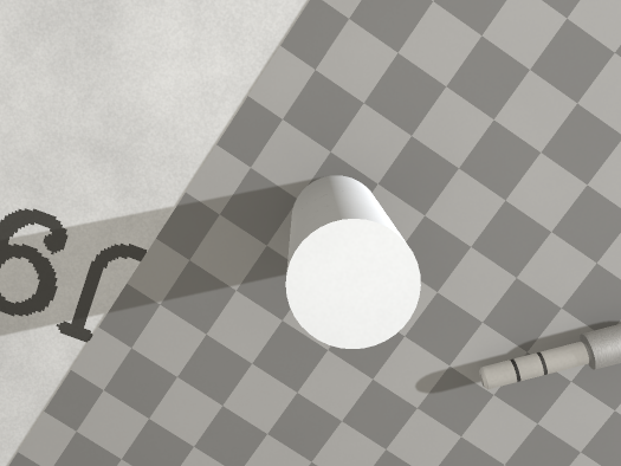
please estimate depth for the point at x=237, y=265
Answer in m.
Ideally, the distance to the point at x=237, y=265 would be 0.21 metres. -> 0.205
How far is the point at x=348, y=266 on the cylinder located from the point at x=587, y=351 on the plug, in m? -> 0.101
